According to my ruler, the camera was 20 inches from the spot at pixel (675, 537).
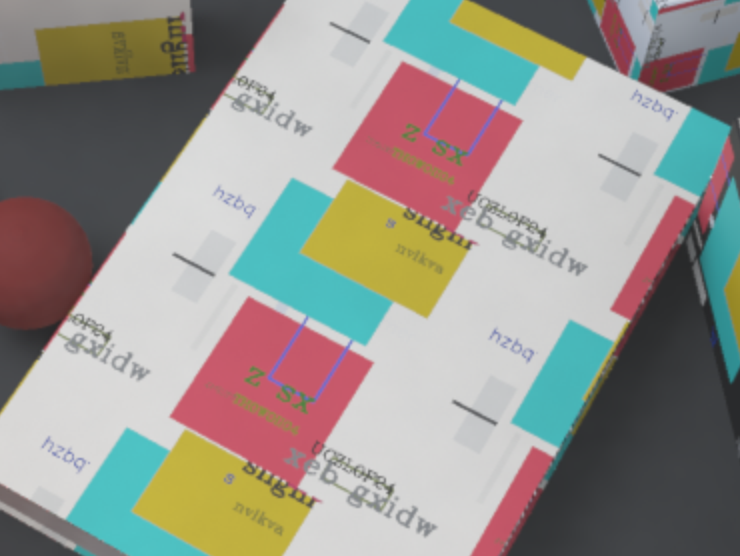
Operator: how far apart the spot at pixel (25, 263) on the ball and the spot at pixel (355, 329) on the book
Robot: It comes to 3.2 inches.
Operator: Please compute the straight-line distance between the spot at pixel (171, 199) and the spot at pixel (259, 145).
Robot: It comes to 1.1 inches.
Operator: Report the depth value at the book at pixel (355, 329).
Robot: That's 19.9 inches.
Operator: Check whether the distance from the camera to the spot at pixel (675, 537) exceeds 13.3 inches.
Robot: yep
